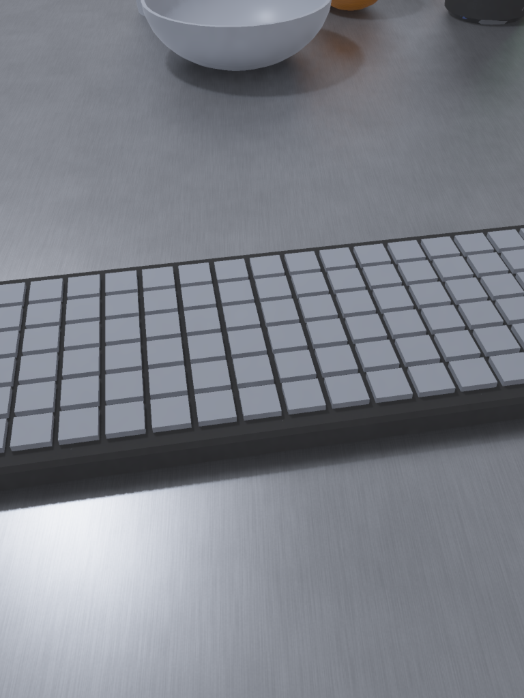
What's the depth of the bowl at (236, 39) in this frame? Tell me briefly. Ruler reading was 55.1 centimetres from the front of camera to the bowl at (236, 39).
Based on your figure, 55.1 centimetres.
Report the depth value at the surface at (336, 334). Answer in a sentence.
It's 33.3 centimetres away.
